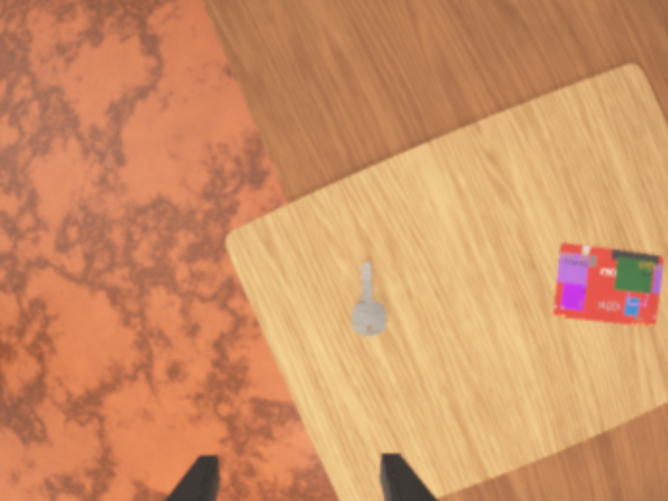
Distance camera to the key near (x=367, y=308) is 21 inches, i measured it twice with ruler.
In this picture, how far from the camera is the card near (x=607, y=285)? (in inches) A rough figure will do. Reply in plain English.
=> The range from the camera to the card near (x=607, y=285) is 20 inches.
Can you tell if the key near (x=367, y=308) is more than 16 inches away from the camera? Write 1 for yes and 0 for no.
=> 1
